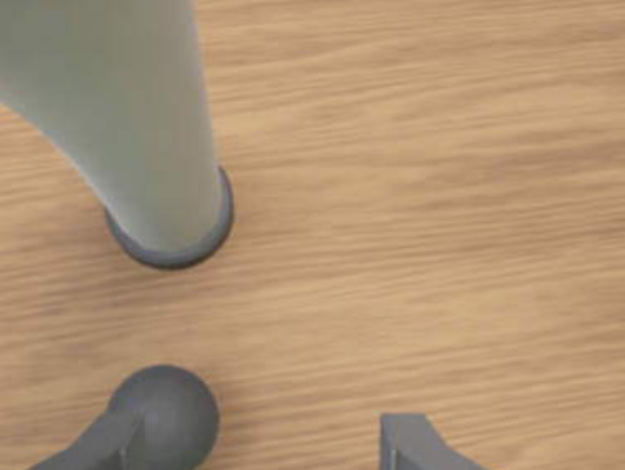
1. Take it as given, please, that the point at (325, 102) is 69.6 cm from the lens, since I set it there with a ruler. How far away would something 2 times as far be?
139.2 cm.
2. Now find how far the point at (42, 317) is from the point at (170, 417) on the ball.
18.3 cm.
